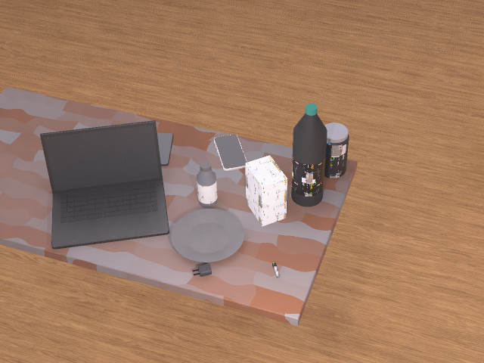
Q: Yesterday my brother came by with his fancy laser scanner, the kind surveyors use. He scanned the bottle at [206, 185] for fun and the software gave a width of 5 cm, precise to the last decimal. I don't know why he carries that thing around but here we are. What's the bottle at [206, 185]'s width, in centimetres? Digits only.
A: 5
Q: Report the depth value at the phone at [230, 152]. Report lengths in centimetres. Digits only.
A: 237
